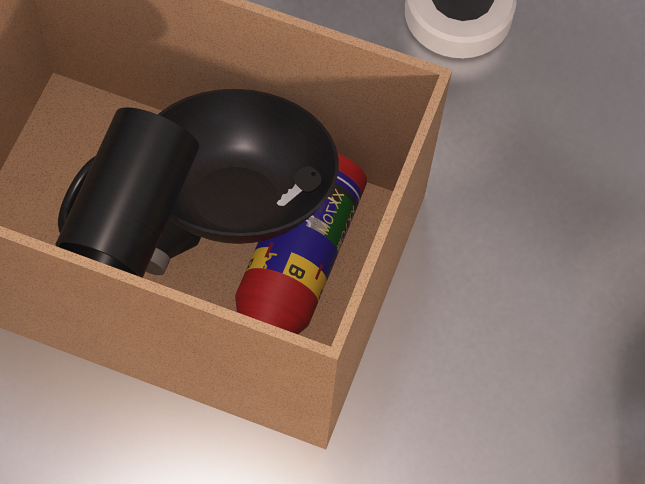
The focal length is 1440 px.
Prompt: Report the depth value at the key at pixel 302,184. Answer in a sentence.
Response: The depth is 1191 mm.

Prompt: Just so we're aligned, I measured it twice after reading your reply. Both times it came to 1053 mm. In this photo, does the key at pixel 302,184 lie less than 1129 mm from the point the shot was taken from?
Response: yep

